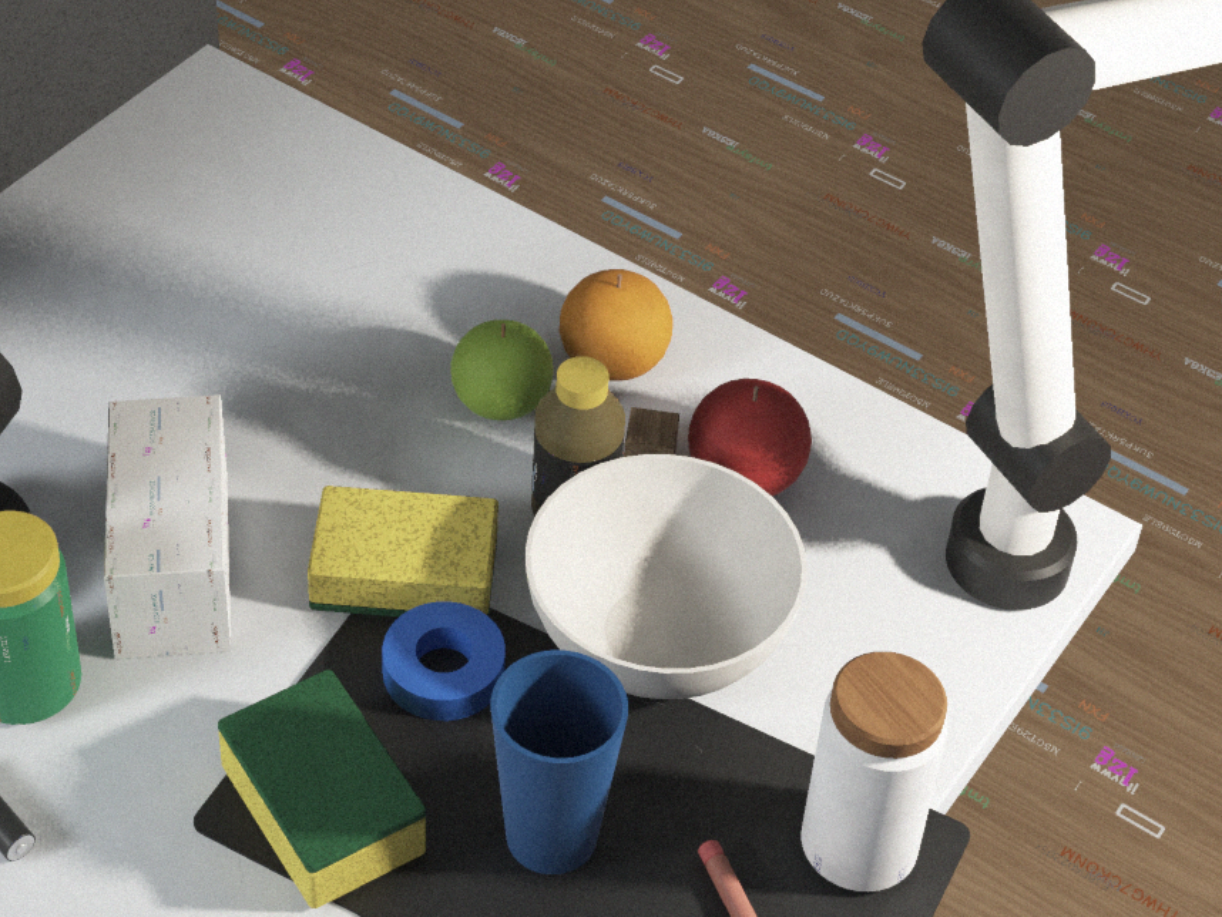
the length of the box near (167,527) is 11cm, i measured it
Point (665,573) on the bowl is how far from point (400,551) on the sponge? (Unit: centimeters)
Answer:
11.6
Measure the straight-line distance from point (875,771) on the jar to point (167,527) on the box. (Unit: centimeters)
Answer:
30.7
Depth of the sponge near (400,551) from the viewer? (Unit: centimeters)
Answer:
102.7
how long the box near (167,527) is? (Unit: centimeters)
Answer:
11
